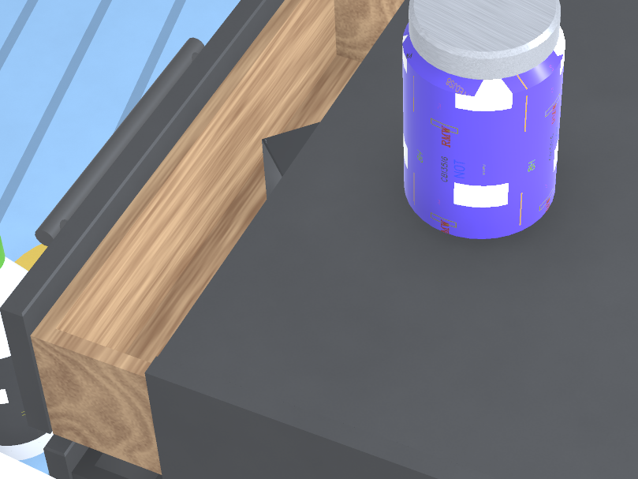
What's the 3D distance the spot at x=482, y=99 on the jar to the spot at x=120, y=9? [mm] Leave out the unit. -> 702
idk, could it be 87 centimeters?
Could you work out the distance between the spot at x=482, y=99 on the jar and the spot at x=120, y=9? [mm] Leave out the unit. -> 702
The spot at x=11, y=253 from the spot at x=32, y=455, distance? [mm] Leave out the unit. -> 170
